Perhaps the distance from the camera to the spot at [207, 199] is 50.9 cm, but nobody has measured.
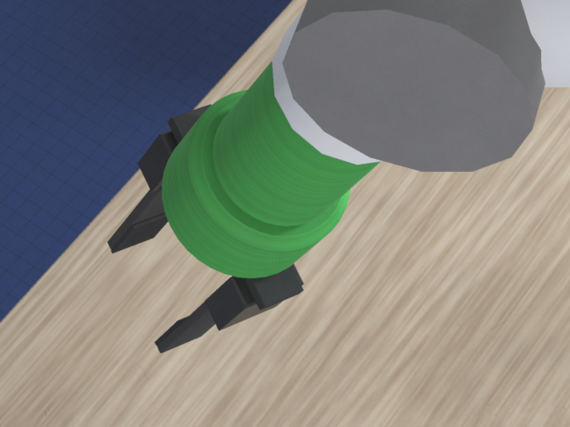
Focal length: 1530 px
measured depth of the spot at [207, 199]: 58.7 cm
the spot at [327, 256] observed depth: 115.4 cm
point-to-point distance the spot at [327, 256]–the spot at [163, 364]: 15.1 cm
